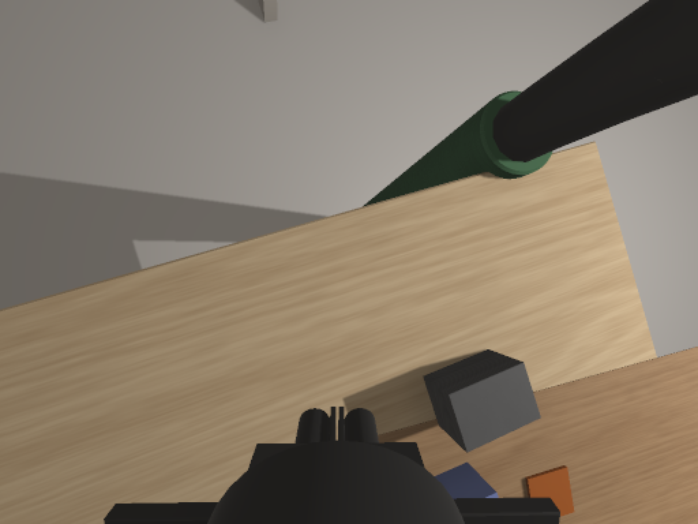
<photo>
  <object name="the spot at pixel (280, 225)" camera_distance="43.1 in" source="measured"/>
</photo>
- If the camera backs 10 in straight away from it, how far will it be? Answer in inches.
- 53.1 in
